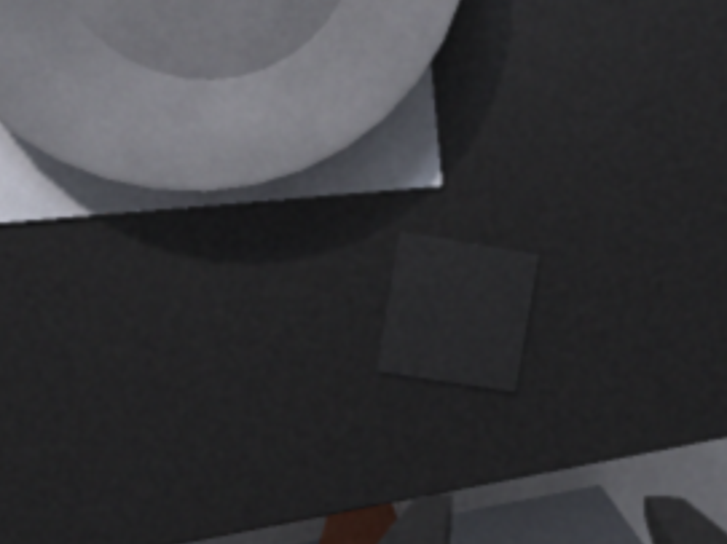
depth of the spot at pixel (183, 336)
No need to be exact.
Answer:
0.32 m
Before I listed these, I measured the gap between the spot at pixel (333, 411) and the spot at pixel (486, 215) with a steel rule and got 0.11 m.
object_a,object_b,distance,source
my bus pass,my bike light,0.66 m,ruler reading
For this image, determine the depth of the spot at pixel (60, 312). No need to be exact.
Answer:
0.33 m
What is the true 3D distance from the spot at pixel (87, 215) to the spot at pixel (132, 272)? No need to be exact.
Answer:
0.03 m
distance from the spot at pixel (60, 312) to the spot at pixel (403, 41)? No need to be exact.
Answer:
0.19 m
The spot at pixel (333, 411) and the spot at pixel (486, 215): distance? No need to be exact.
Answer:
0.11 m
